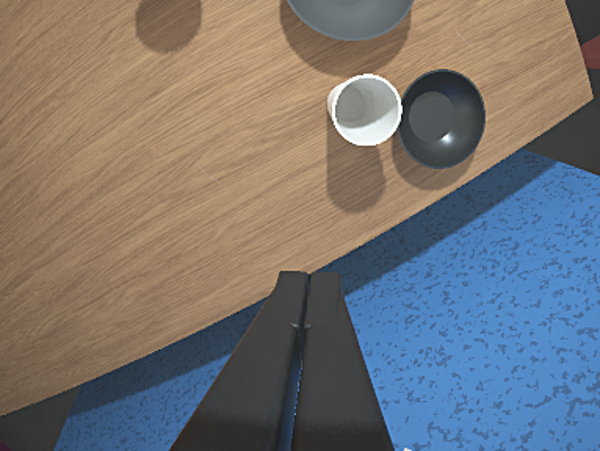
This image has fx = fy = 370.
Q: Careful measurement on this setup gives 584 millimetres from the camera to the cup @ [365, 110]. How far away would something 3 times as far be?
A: 1752 millimetres
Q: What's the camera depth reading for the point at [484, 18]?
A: 543 millimetres
